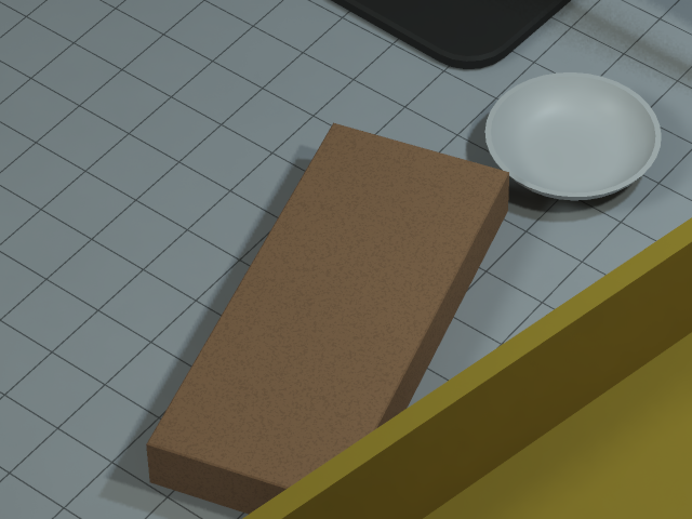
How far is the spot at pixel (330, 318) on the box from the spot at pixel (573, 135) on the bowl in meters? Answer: about 0.2 m
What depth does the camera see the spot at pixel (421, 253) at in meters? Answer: about 1.53 m
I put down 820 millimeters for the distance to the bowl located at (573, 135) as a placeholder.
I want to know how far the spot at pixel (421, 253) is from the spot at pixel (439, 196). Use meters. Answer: about 0.04 m
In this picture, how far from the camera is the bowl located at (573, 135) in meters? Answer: about 1.62 m
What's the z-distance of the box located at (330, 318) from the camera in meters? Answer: about 1.5 m
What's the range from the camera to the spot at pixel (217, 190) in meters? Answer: about 1.6 m
